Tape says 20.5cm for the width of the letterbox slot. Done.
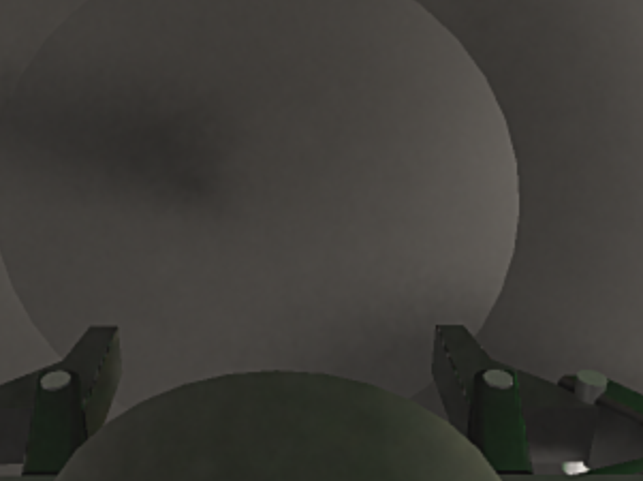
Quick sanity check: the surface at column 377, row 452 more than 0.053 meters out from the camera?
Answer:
Yes
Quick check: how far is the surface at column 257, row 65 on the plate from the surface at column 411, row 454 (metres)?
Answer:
About 0.114 meters
